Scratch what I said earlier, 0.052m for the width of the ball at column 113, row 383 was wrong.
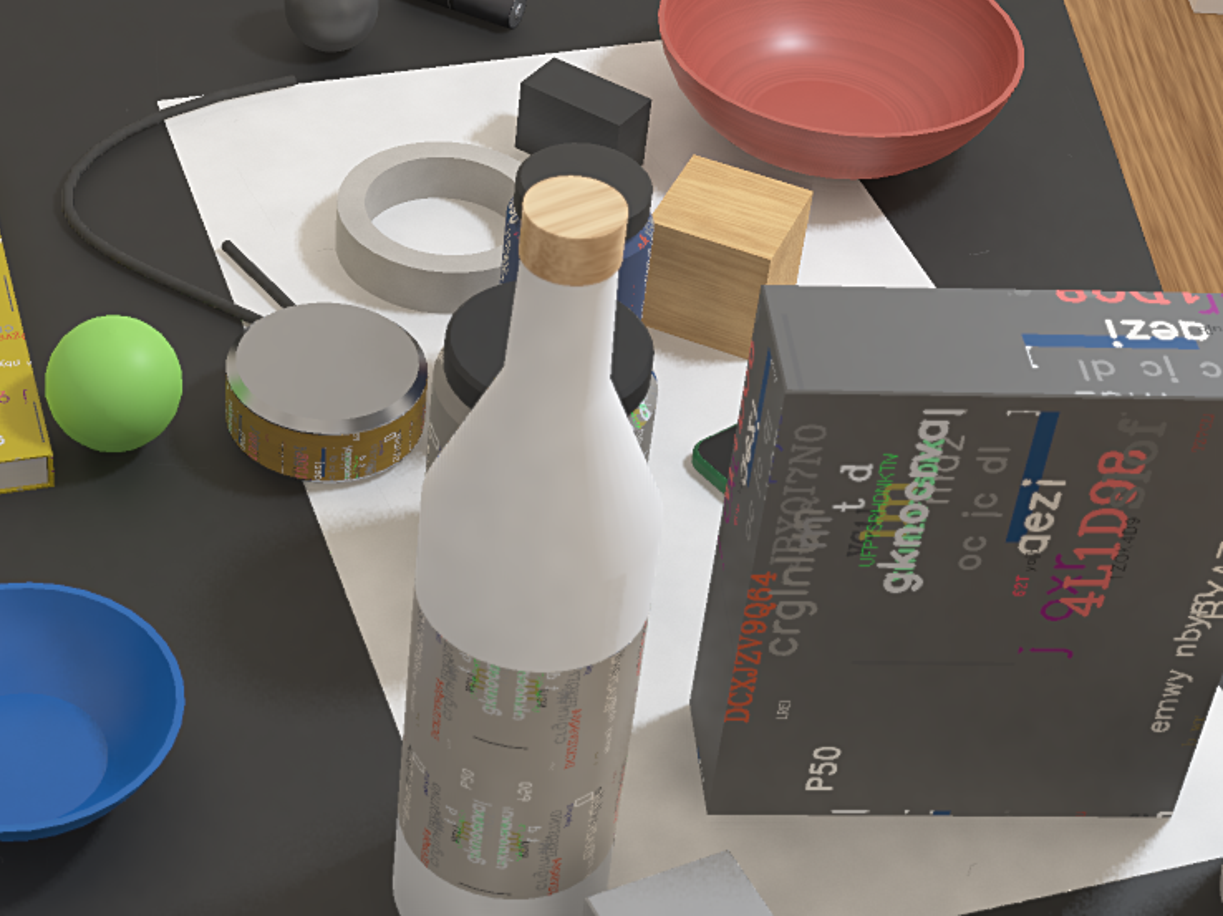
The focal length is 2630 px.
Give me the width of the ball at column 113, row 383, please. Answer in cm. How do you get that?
Distance from the camera ≈ 107.9 cm
Edge pixels: (45, 384), (181, 384)
Apparent size = 181 − 45 = 136 px
Real size = distance from the camera × apparent size / focal length = 107.9 × 136 / 2630 = 5.6 cm
